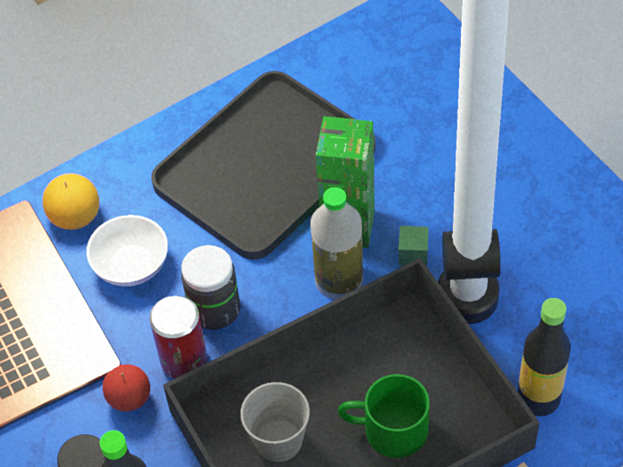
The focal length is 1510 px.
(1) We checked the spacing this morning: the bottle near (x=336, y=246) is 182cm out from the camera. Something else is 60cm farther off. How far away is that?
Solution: That would be 242cm.
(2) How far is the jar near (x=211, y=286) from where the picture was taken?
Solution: The camera depth at the jar near (x=211, y=286) is 182cm.
